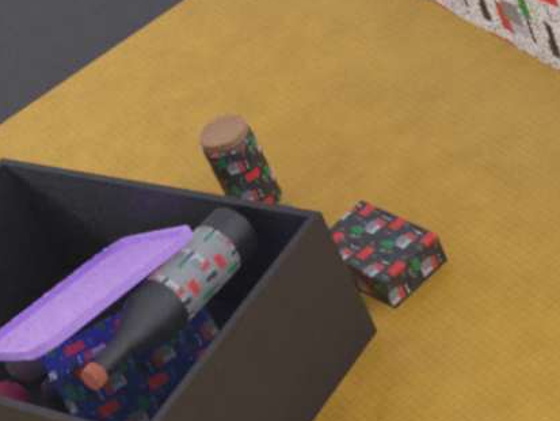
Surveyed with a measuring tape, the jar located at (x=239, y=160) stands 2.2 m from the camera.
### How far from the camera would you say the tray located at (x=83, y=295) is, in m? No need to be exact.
The camera is 2 m from the tray located at (x=83, y=295).

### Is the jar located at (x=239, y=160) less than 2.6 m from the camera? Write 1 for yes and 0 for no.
1

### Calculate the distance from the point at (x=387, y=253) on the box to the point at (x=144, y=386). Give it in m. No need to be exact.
0.3 m

